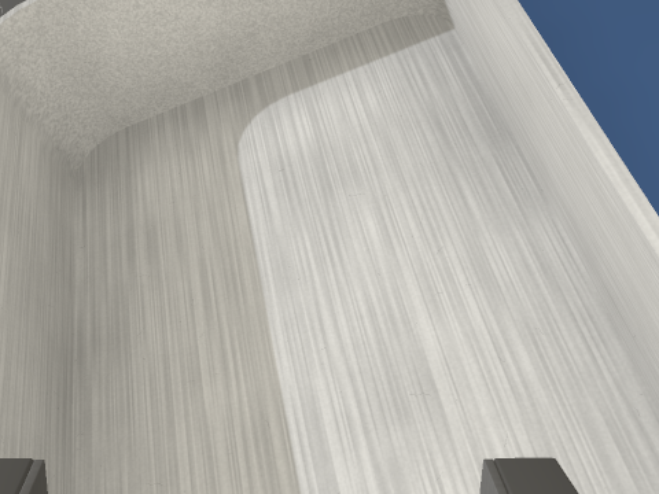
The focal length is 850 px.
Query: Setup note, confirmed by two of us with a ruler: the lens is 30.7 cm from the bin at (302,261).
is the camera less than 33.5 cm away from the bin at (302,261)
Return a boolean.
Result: true
